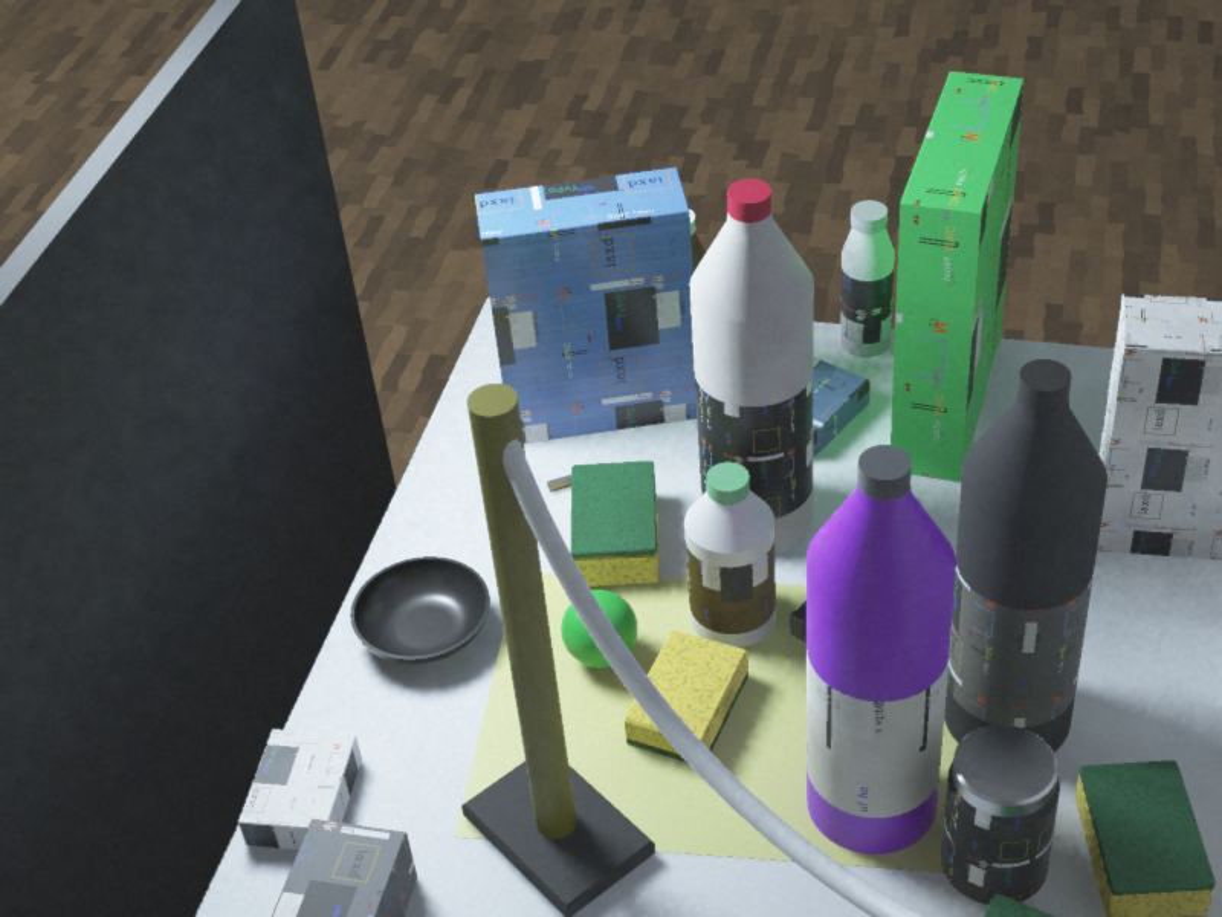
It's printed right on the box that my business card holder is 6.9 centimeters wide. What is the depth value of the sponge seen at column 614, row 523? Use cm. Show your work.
Physical size ≈ 6.5 cm
Edge pixels: (572, 525), (656, 521)
Size in pixels = √((656 − 572)² + (525 − 521)²) = 84 px
Focal length ≈ 1810 px
Depth = focal length × physical size ÷ size in pixels = 1810 × 6.5 ÷ 84 = 140.1 cm
